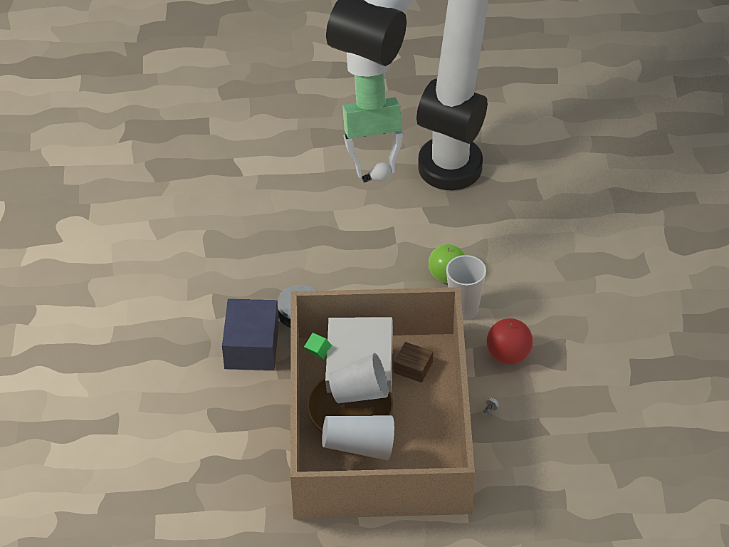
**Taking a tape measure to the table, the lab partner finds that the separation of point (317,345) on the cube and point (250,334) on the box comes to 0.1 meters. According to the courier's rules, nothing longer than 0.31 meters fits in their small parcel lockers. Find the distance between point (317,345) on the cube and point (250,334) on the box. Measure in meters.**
Straight line: 0.1 meters.

